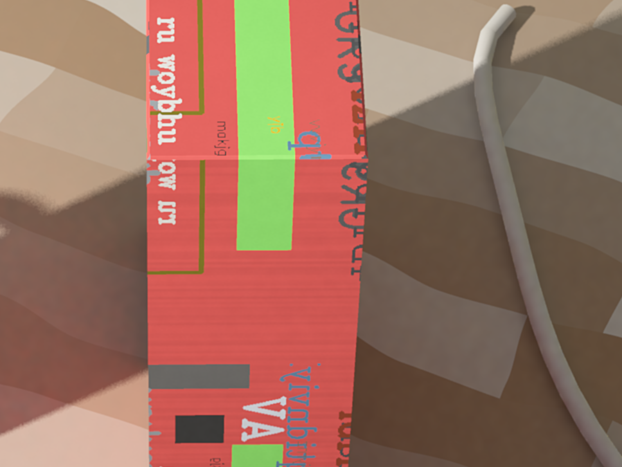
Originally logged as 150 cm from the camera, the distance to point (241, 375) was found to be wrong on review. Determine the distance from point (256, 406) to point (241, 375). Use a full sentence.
Taking depth into account, point (256, 406) and point (241, 375) are 1.5 cm apart.
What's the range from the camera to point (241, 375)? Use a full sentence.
Seen from the camera, point (241, 375) lies at a depth of 97.4 cm.
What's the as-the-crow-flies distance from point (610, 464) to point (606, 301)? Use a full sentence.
The vector from point (610, 464) to point (606, 301) has a length of 7.3 cm.
